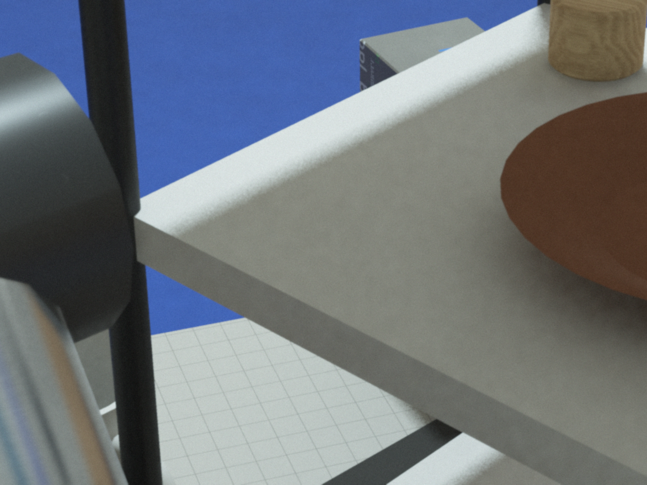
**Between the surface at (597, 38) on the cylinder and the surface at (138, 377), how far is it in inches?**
Around 8.3 inches, point to point.

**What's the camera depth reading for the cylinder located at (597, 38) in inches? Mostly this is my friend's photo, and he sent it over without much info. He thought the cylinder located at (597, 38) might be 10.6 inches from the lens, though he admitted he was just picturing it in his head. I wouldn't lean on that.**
27.6 inches from the camera.

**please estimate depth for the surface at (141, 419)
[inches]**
Estimated at 26.5 inches.

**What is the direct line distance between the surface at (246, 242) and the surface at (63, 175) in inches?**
Just about 7.8 inches.

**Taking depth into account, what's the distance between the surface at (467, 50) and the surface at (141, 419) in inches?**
Looks like 7.7 inches.

